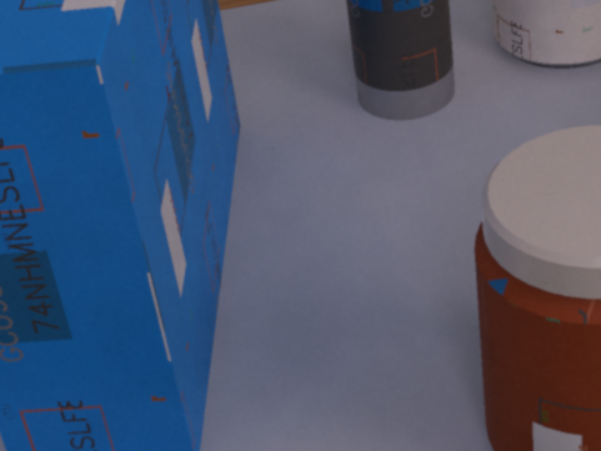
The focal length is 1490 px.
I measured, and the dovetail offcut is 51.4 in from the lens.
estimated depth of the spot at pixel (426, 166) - 24.5 in
